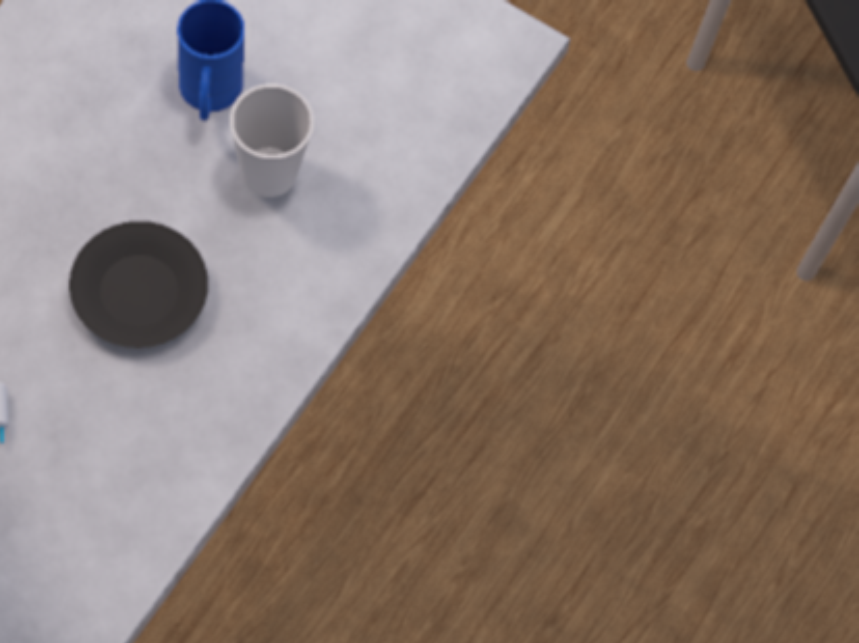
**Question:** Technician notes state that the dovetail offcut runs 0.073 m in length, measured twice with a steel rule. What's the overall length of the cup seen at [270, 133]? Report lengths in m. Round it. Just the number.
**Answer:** 0.1

